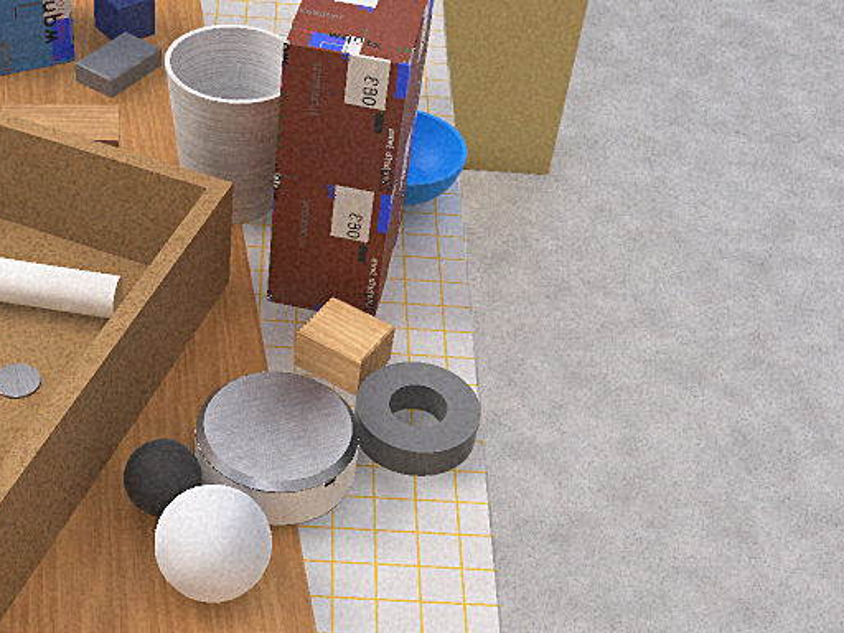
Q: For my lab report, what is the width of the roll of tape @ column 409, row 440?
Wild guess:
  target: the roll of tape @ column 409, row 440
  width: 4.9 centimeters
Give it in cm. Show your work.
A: Depth ≈ 78.6 cm
Opposite edges: (354, 408), (476, 429)
Span in the image = sqrt((476 - 354)^2 + (429 - 408)^2) = 124 px
Focal length ≈ 1460 px
Real span = depth * span in the image / focal length = 78.6 * 124 / 1460 = 6.7 cm
